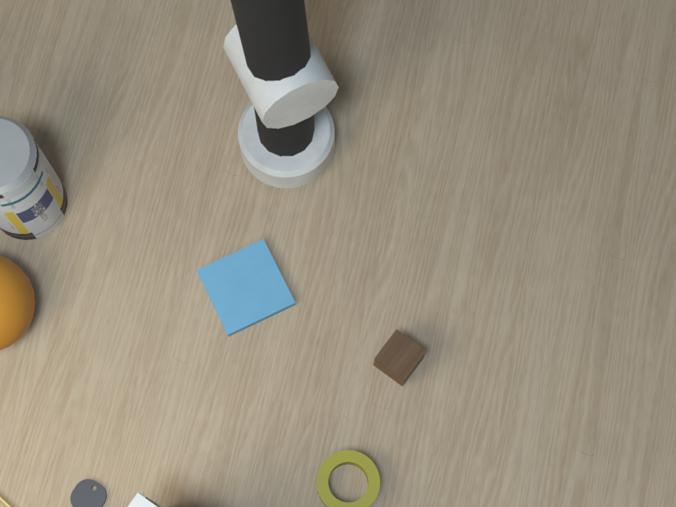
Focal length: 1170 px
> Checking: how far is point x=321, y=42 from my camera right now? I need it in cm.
106.1 centimetres
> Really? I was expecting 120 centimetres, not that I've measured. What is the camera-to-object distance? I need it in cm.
106.1 centimetres
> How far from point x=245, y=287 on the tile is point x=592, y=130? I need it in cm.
33.7 centimetres
